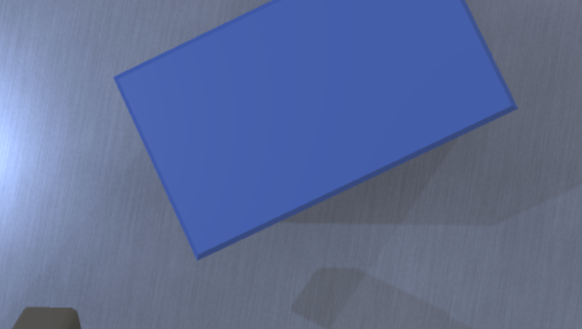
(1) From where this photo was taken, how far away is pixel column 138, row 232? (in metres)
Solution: 0.172 metres
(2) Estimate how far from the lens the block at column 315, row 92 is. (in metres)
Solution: 0.115 metres
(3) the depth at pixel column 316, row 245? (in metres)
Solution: 0.167 metres
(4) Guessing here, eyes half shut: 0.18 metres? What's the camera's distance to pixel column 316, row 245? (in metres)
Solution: 0.167 metres
